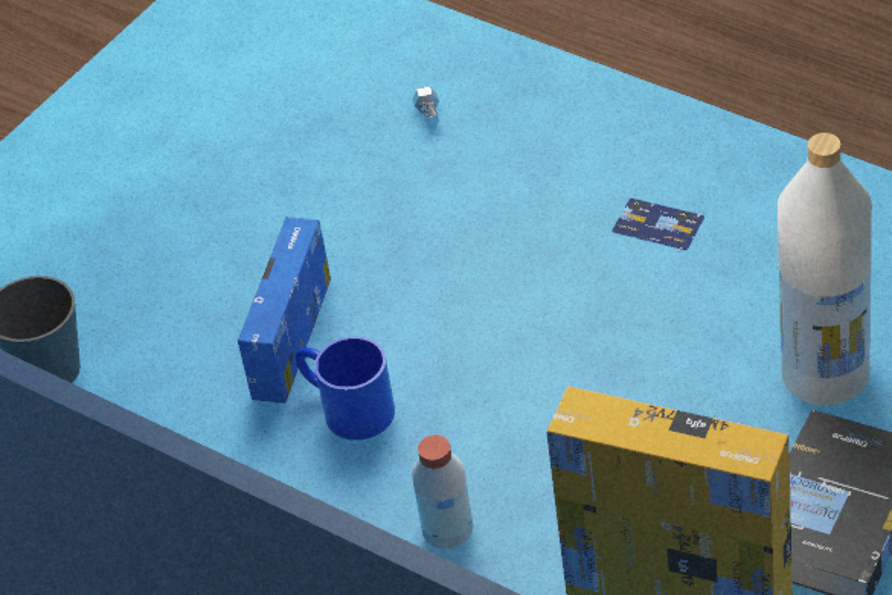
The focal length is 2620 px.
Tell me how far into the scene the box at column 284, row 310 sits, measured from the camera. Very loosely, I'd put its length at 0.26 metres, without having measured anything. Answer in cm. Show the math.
Actual size ≈ 19.4 cm
Edges: (252, 398), (316, 221)
Size in the image = √((316 − 252)² + (398 − 221)²) = 188 px
Depth = focal length × actual size ÷ size in the image = 2620 × 19.4 ÷ 188 = 270.4 cm
